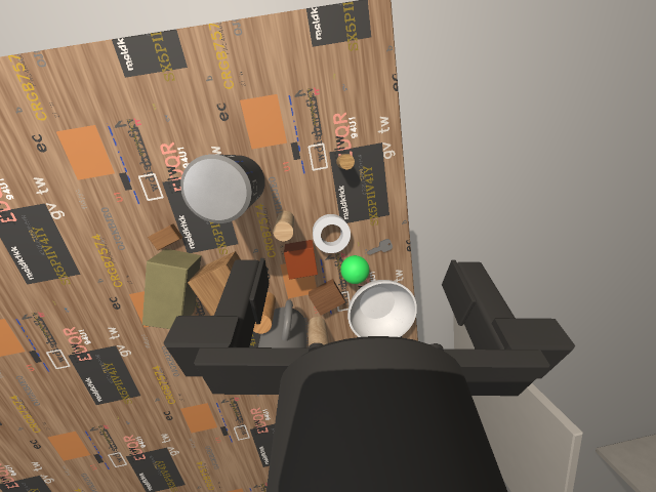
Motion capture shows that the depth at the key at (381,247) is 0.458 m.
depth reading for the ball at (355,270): 0.421 m.
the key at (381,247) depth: 0.458 m.
